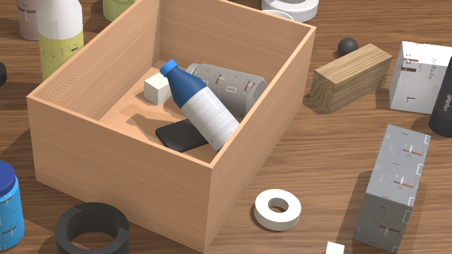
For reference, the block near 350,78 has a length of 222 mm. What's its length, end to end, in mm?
222 mm.

